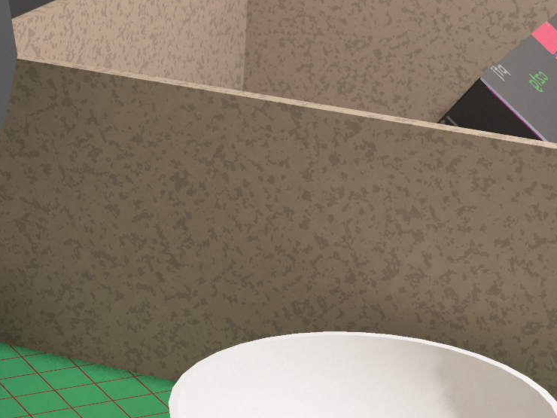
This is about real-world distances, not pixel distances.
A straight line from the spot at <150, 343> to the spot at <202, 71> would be 25.6 cm long.
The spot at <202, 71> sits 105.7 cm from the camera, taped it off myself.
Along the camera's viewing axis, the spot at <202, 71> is 105.7 cm out.
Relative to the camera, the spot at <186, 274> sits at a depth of 80.5 cm.
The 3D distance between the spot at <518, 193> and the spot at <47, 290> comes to 21 cm.
